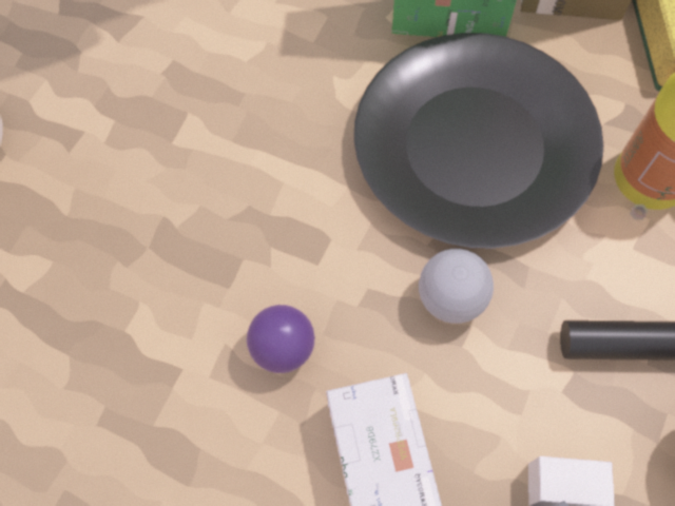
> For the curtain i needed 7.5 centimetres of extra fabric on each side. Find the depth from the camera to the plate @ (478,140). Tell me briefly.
Approximately 55.8 centimetres.
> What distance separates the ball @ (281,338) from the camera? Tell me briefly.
That's 46.5 centimetres.
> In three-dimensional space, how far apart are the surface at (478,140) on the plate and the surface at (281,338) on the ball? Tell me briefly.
21 centimetres
